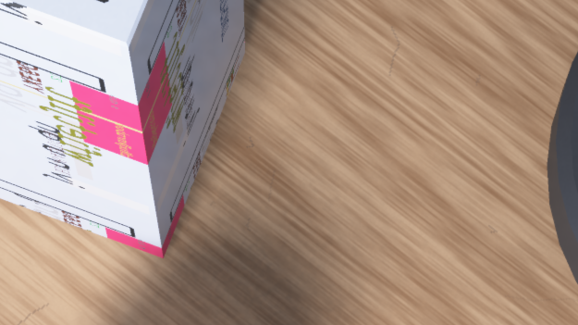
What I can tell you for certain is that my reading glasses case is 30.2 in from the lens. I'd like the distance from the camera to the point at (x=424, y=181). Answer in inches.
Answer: About 32.6 in
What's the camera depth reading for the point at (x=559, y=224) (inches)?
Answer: About 32 in
